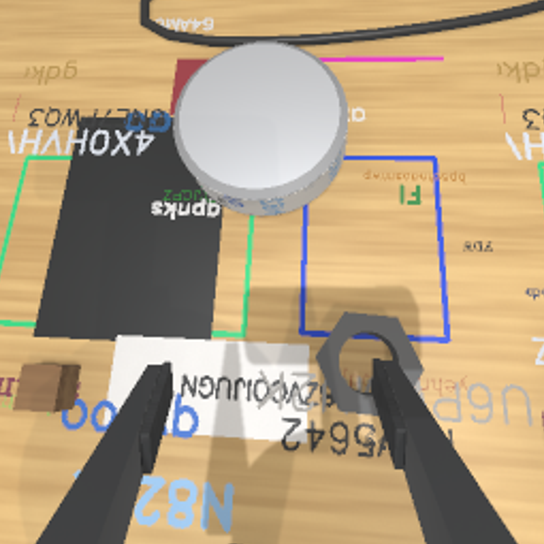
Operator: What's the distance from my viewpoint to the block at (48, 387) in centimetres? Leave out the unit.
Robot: 23.6
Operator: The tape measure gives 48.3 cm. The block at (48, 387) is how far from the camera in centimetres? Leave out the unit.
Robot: 48.3
